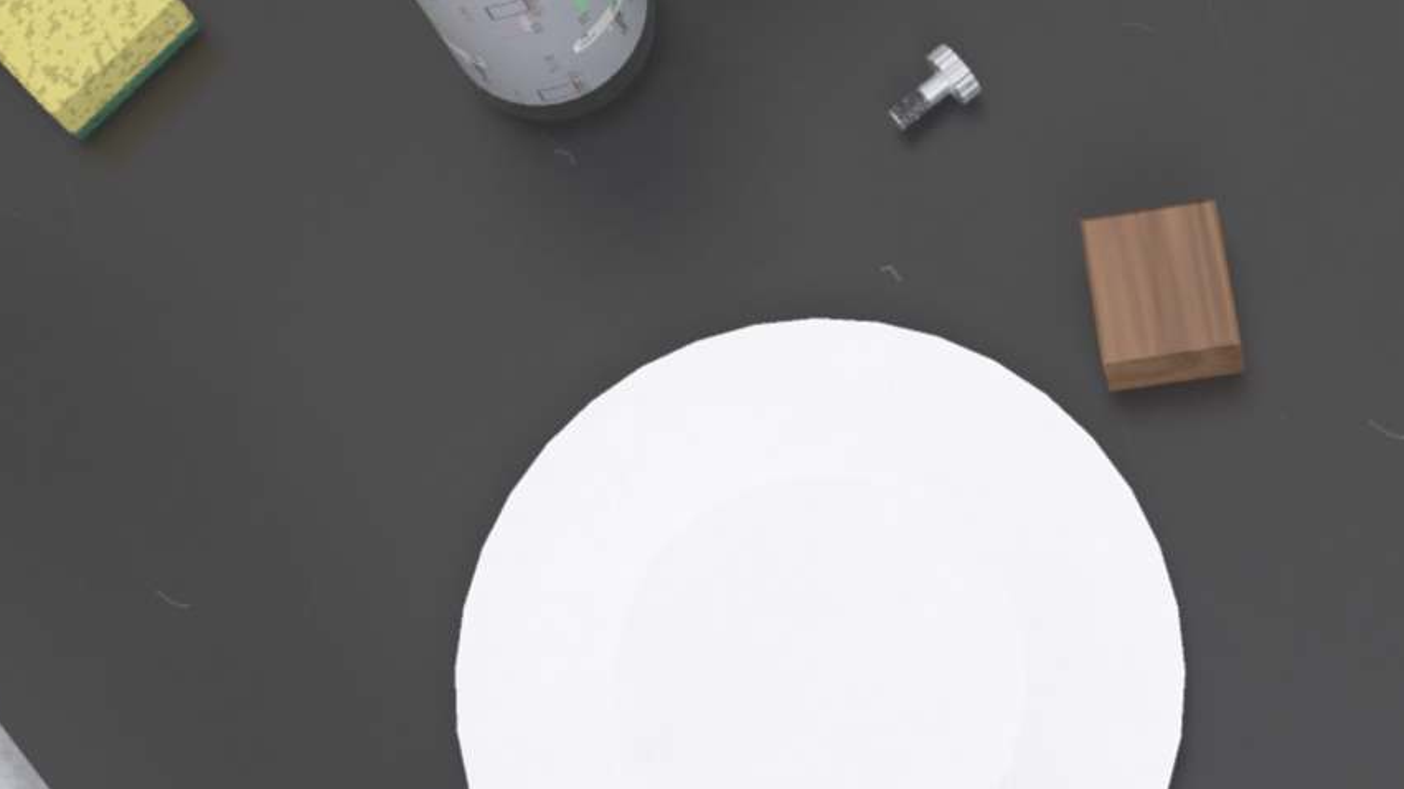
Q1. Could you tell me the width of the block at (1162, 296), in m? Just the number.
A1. 0.04

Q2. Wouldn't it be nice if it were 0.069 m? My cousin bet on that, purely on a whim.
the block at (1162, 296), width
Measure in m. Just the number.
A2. 0.04

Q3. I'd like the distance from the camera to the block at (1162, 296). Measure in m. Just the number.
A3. 1.014

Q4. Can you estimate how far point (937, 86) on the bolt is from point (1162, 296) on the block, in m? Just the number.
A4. 0.104

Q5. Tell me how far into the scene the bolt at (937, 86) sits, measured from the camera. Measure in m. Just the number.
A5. 1.076

